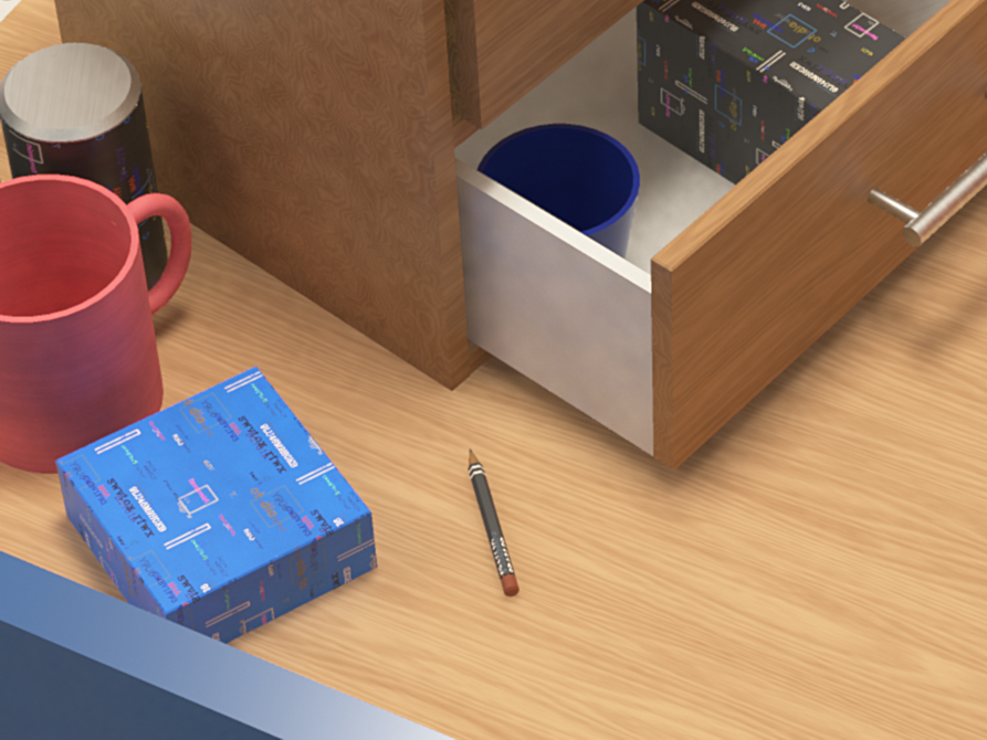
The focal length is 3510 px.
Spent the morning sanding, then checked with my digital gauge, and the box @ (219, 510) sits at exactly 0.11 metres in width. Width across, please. 0.11 metres
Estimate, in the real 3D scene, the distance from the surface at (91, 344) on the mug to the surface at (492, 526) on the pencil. 0.2 metres
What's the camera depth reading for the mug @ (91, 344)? 1.57 metres
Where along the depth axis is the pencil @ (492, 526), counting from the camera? 1.59 metres
